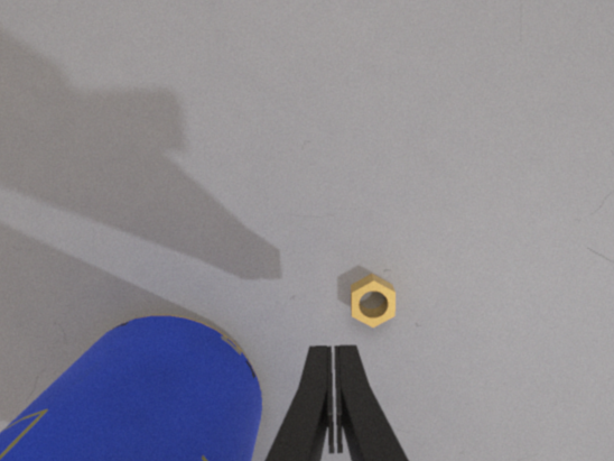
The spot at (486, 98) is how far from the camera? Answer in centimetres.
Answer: 15 centimetres or so.
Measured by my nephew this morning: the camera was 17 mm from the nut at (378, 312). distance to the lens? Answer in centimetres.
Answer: That 17 mm doesn't fit this picture. I'd estimate 17 centimetres.
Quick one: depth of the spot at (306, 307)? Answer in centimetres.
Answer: Roughly 17 centimetres.
